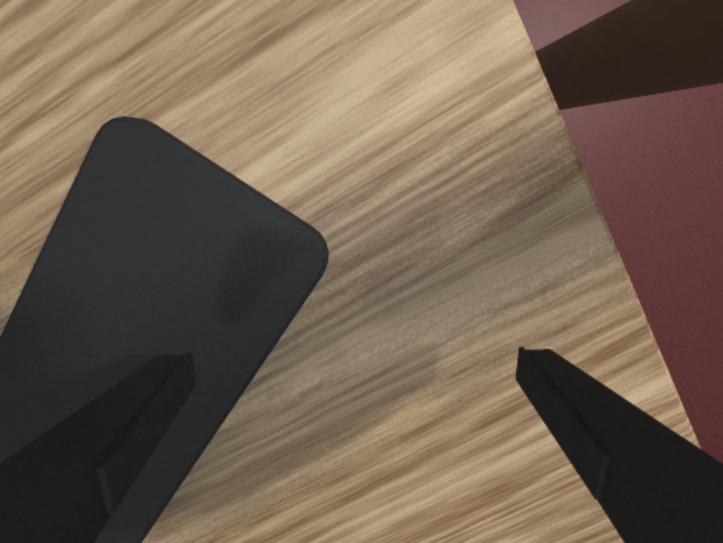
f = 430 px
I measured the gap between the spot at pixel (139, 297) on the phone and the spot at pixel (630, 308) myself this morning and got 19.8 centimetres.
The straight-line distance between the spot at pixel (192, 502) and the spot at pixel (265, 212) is 14.9 centimetres.
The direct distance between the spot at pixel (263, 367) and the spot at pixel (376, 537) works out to 10.7 centimetres.
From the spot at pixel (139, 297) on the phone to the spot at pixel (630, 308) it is 19.8 centimetres.
